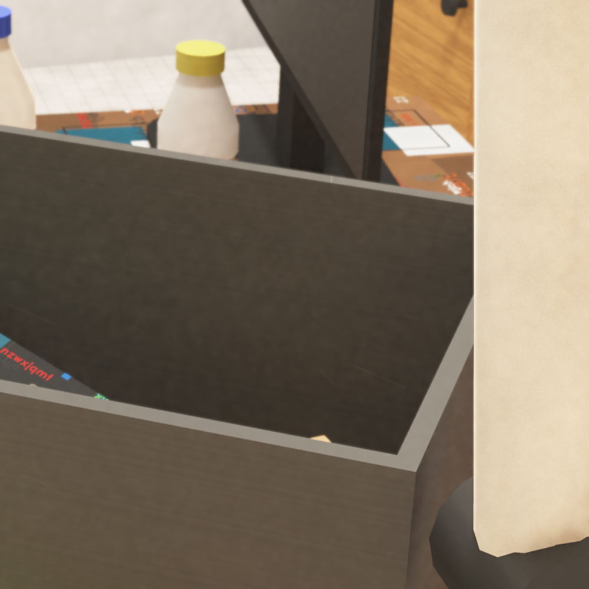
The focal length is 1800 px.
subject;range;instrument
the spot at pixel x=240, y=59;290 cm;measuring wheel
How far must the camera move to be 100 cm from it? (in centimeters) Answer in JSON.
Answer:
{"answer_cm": 190}
